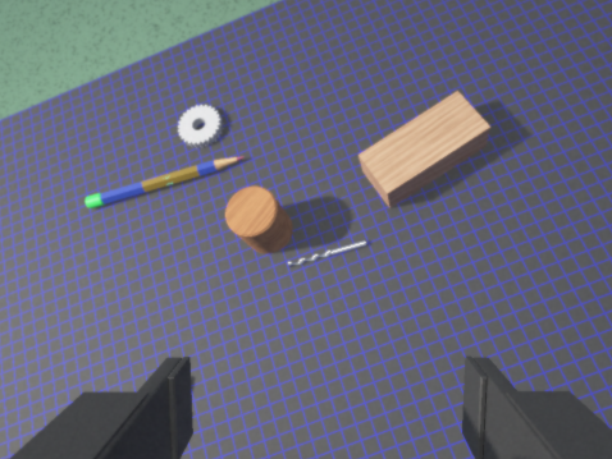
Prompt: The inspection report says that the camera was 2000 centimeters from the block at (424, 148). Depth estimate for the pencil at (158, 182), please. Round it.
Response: 42 centimeters.

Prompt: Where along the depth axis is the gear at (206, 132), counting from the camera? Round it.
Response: 42 centimeters.

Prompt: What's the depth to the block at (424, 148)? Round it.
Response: That 2000 centimeters doesn't fit this picture. I'd estimate 35 centimeters.

